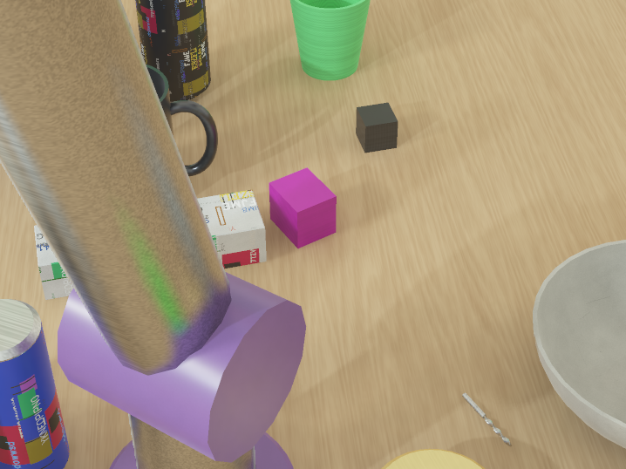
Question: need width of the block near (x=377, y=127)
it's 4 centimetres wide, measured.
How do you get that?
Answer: Real span = 4.0 cm, as given
Answer: 4.0 cm
